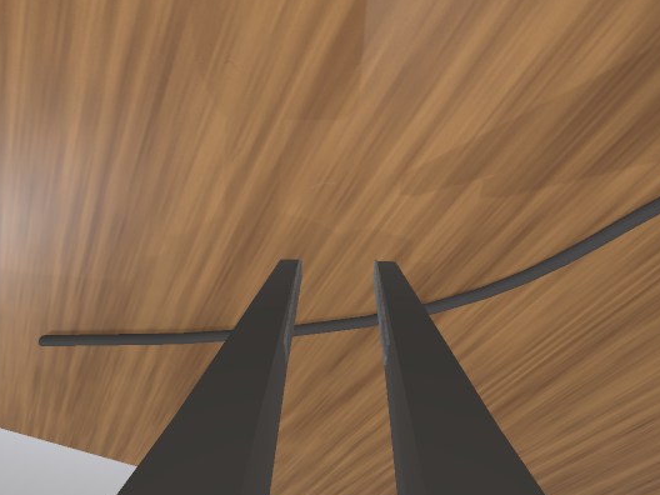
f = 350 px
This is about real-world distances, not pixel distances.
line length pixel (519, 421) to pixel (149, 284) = 221 mm.
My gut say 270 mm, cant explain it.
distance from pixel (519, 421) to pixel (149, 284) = 221 mm.
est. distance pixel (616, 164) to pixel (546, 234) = 34 mm.
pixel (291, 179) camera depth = 132 mm.
